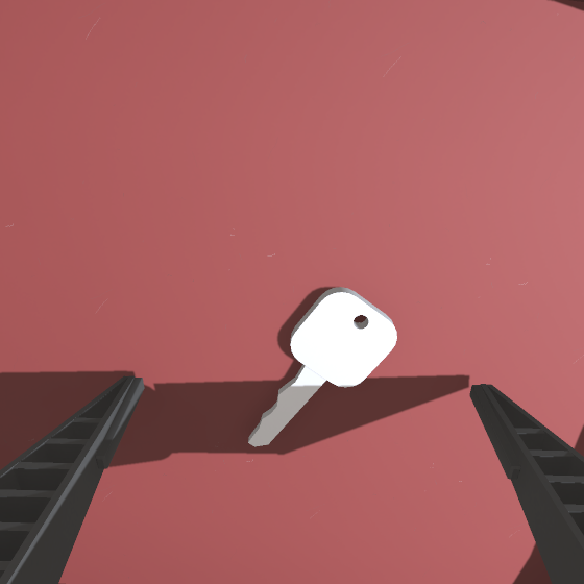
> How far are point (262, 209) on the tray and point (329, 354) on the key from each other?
I'd say 4.2 centimeters.
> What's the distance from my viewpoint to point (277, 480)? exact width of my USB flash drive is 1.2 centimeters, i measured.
Roughly 14.9 centimeters from the viewpoint.
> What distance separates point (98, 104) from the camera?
10.9 centimeters, roughly.
